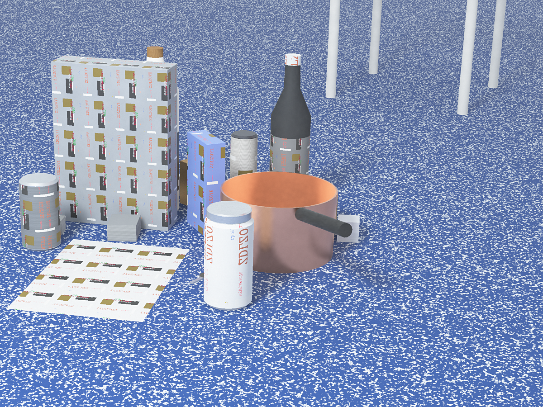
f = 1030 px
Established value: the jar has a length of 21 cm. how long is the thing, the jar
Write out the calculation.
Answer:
Real size = 21.0 cm (given)
So the length is 21.0 cm.
